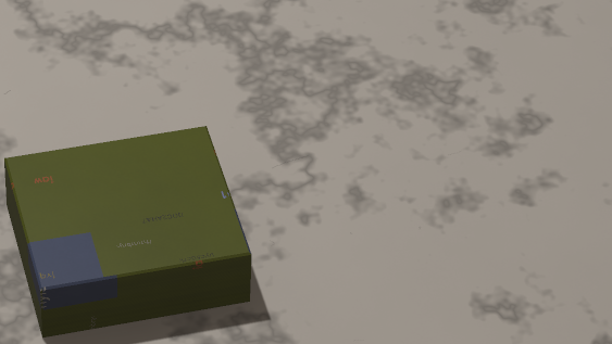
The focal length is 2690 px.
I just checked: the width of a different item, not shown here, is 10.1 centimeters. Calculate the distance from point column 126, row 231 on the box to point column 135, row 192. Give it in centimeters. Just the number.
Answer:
2.1
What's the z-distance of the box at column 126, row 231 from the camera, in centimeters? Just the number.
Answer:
102.3
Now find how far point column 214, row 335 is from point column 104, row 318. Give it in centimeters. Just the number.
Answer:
4.2
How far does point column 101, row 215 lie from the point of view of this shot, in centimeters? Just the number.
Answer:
102.8
